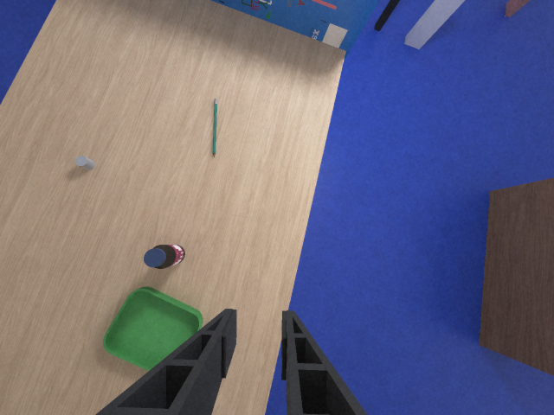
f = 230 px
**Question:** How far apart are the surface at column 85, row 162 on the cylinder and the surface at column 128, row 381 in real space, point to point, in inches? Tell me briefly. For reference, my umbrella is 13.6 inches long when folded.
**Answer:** Roughly 17.3 inches in a straight line.

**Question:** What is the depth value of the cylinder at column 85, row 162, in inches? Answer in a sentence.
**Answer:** Its depth is about 18.8 inches.

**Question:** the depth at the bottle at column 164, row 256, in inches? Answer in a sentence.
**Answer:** The bottle at column 164, row 256 sits about 15 inches away.

